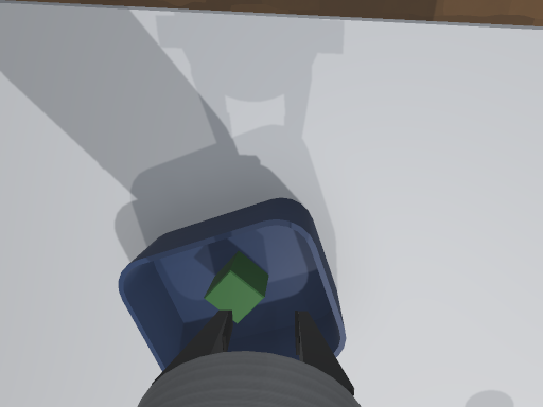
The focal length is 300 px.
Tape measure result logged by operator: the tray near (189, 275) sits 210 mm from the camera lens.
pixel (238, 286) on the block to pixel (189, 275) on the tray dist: 50 mm
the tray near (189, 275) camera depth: 210 mm
